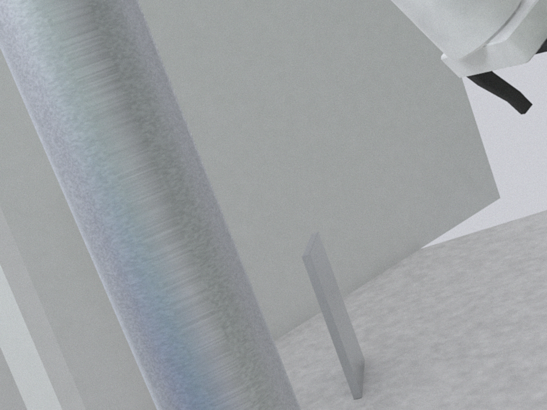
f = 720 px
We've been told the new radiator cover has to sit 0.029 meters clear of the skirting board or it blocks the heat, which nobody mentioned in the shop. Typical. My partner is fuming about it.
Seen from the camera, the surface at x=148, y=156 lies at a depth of 0.207 meters.
